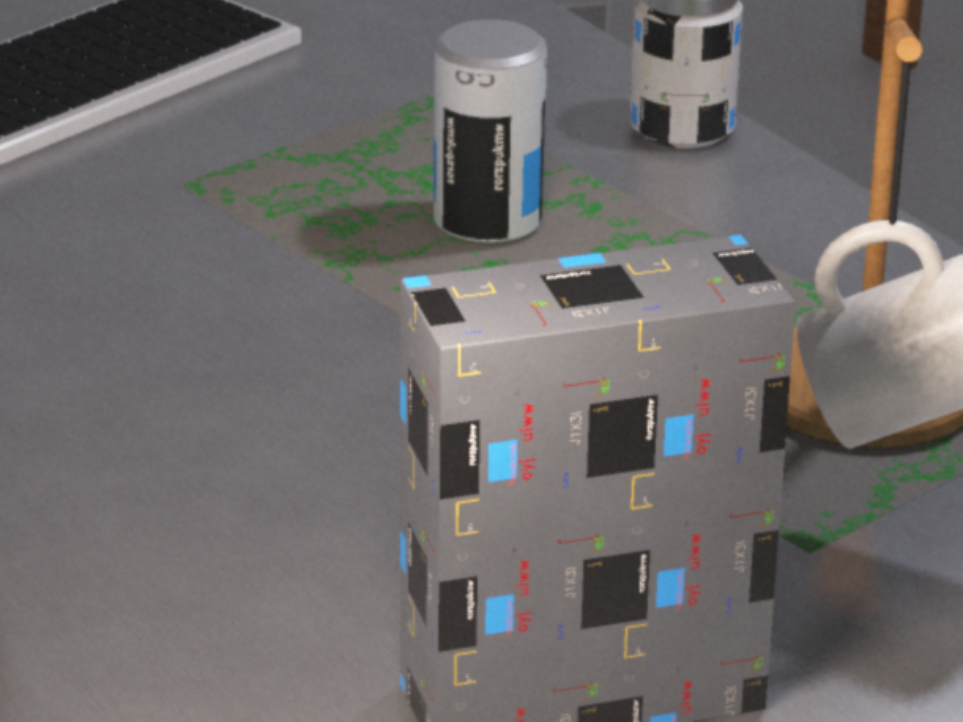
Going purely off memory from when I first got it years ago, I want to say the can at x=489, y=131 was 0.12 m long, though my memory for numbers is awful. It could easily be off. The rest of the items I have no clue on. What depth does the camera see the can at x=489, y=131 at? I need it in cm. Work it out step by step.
Actual span ≈ 13.4 cm
Edge pixels: (485, 245), (491, 19)
Apparent span = sqrt((491 - 485)^2 + (245 - 19)^2) = 226 px
Focal length ≈ 2890 px
Distance = focal length * actual span / apparent span = 2890 * 13.4 / 226 = 171.4 cm
